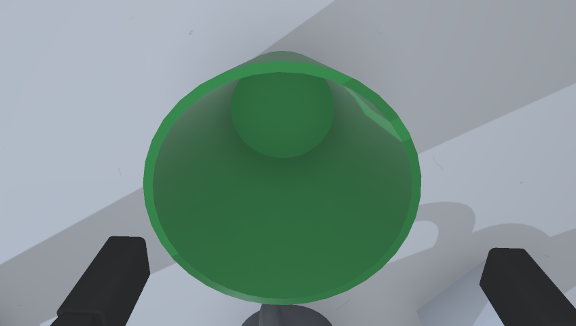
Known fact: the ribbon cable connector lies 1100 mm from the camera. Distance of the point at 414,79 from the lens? 212 mm.
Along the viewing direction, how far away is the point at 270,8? 196 mm.
